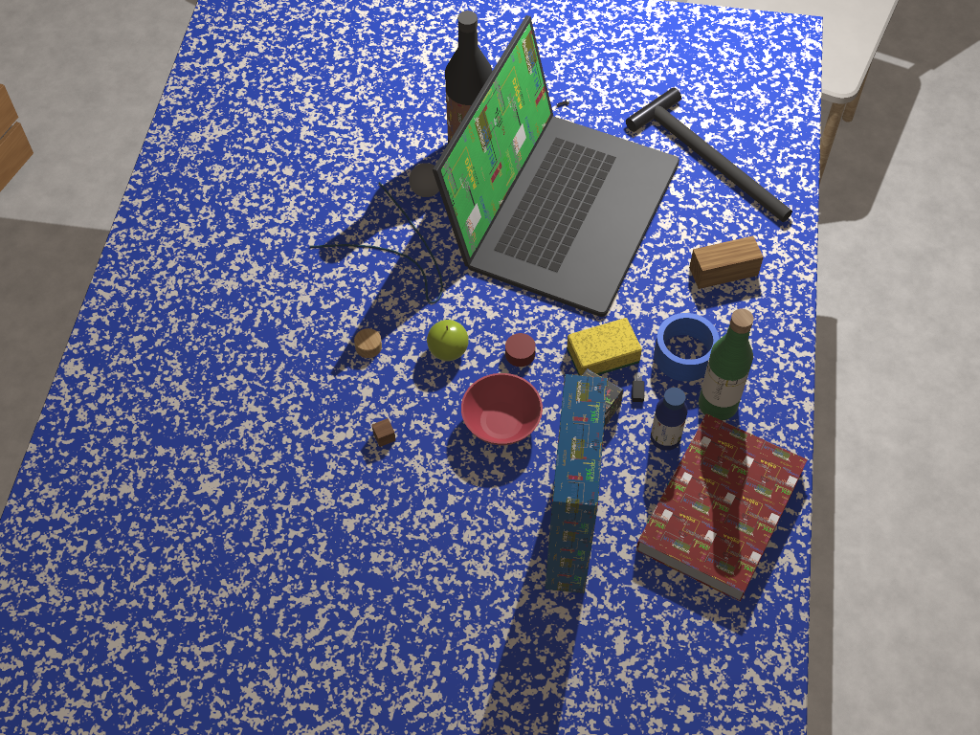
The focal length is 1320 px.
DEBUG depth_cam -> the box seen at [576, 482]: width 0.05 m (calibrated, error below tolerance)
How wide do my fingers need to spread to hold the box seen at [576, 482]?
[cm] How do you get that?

Real size = 5.0 cm (your figure)
Answer: 5.0 cm
